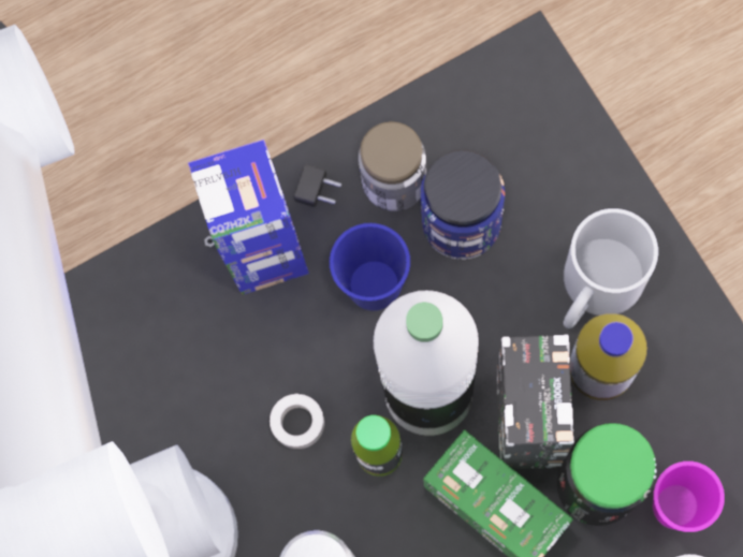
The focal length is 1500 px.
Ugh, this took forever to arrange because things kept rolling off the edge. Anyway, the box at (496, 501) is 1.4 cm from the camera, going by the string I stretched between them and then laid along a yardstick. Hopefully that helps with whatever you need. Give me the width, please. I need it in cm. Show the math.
1.4 cm can't be right, so I'll go by the picture.
Depth ≈ 140.7 cm
Opposite edges: (474, 527), (518, 474)
Size in pixels = √((518 - 474)² + (527 - 474)²) = 69 px
Physical size = depth · size in pixels / focal length = 140.7 · 69 / 1500 = 6.5 cm
